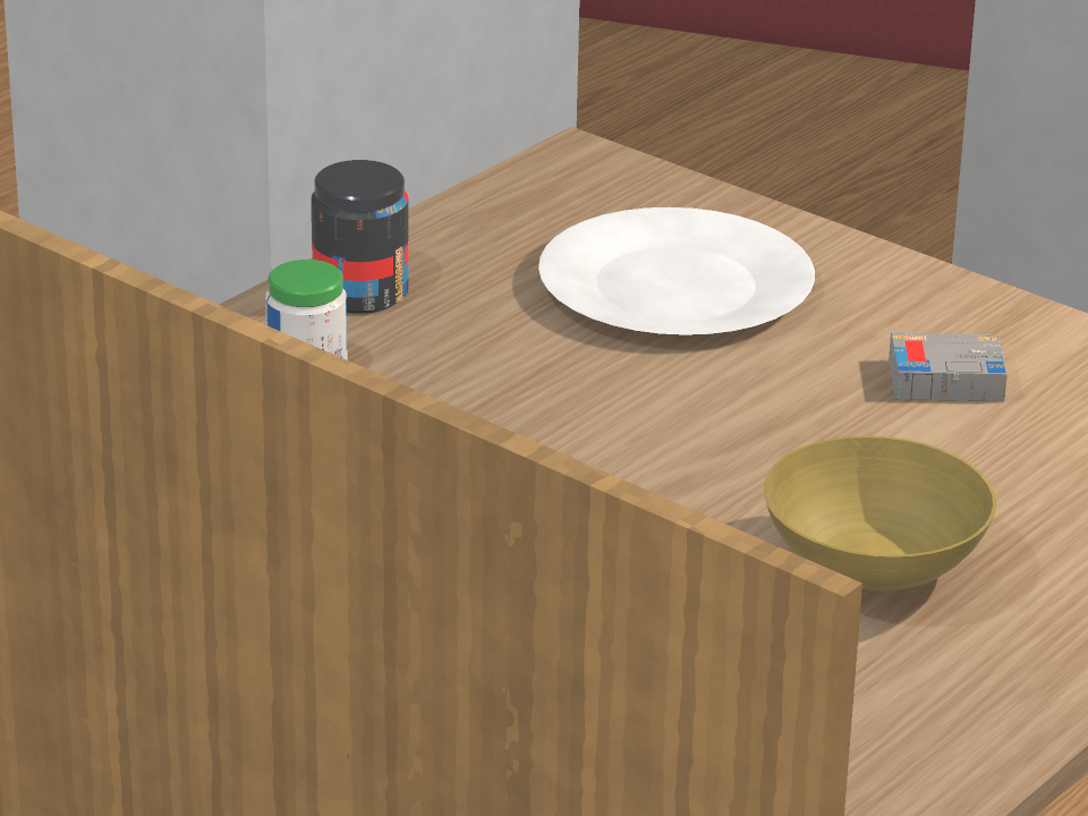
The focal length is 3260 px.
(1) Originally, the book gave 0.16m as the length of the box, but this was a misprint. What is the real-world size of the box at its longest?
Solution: 0.1m
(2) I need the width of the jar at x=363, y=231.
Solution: 0.09m
